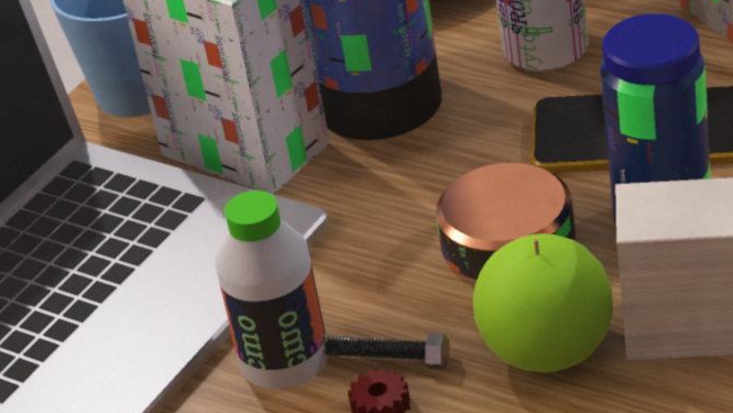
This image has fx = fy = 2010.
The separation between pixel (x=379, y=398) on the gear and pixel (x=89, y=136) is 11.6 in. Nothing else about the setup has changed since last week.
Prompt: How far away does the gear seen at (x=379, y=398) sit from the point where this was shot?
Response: Depth: 35.9 in.

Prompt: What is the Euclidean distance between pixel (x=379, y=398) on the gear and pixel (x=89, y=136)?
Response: It's 11.6 in, as stated.

